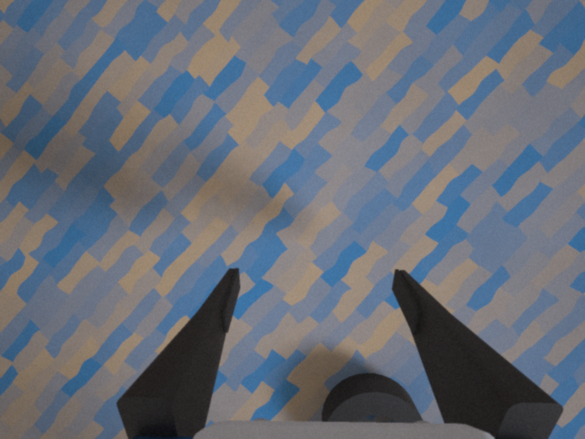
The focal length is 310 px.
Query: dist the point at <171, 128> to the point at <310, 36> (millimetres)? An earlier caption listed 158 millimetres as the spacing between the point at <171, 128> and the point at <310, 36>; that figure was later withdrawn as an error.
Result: 98
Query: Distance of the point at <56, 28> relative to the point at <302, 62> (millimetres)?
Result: 150
